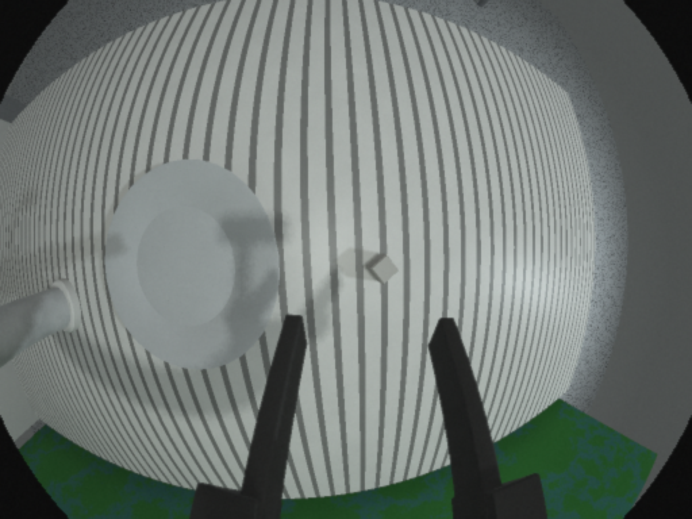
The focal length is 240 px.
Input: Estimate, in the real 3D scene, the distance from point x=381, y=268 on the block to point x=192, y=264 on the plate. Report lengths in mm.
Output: 217
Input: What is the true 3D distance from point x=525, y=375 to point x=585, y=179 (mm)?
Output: 541
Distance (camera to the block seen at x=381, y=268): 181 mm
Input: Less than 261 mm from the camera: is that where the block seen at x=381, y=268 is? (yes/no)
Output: yes
